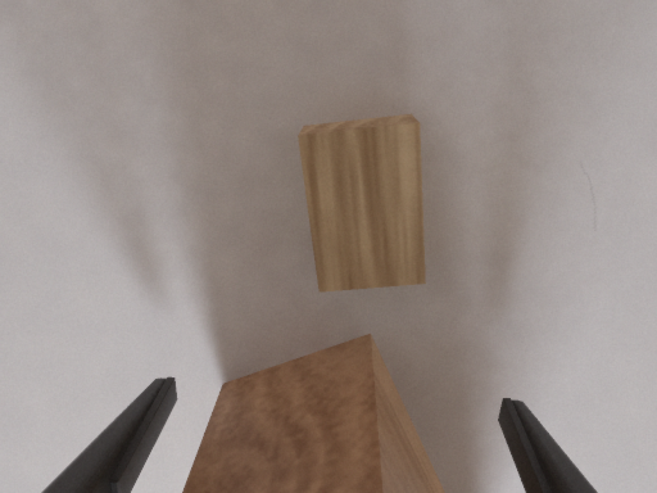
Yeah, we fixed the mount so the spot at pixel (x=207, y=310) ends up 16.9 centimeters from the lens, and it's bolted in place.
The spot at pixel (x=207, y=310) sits 16.9 centimeters from the camera.
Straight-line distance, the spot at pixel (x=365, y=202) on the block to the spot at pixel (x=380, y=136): 1.9 centimeters.
